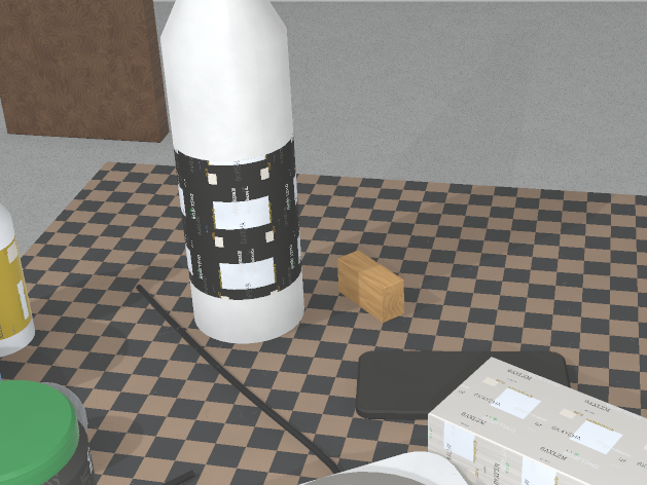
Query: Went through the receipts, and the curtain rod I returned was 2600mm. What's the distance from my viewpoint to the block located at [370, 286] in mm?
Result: The block located at [370, 286] sits about 863mm away.
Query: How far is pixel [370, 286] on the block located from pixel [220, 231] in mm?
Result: It's about 133mm.
